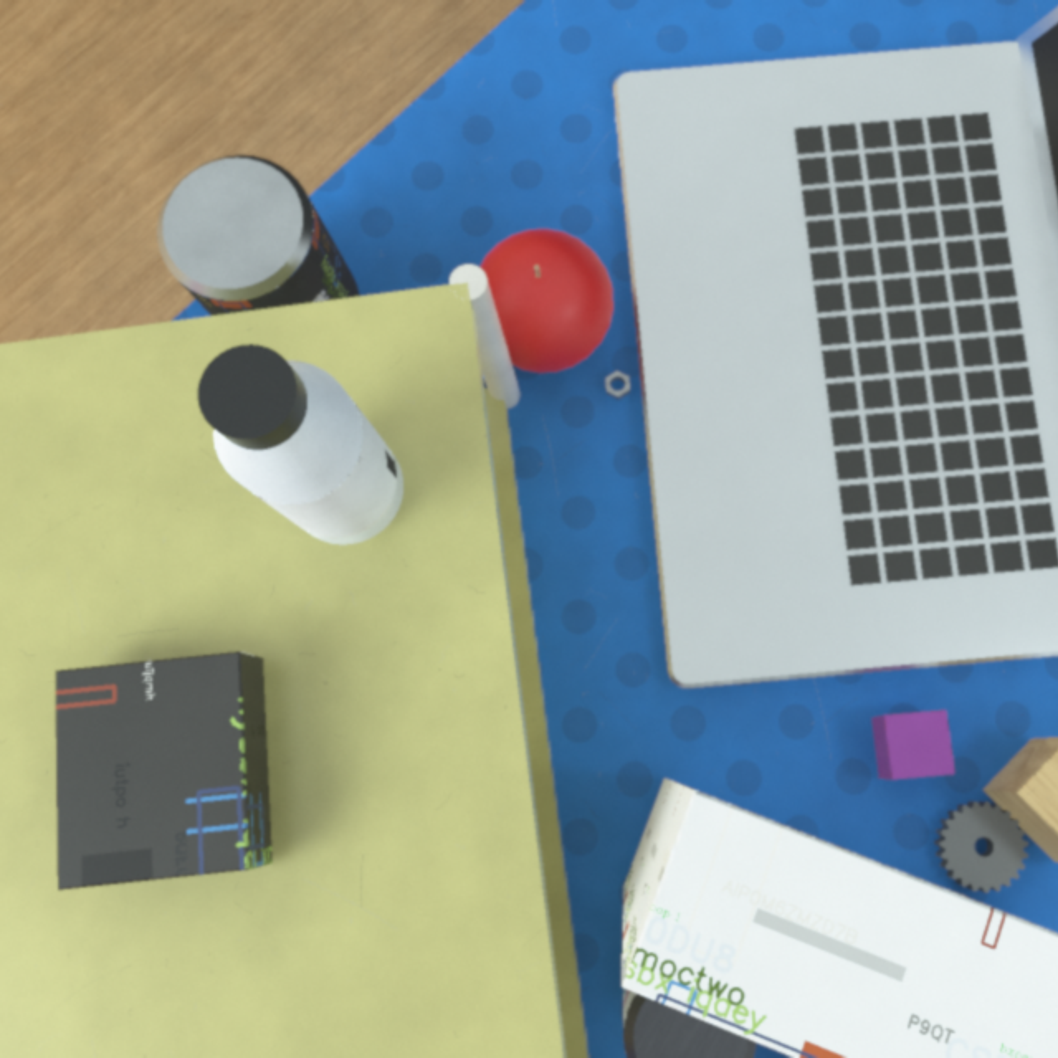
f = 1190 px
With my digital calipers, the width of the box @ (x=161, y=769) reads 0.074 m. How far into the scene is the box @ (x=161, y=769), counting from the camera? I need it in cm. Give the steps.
Physical span = 7.4 cm (your figure)
Opposite edges: (56, 775), (266, 765)
Span in pixels = sqrt((266 - 56)**2 + (775 - 765)**2) = 210 px
Depth = focal length * physical span / span in pixels = 1190 * 7.4 / 210 = 41.9 cm
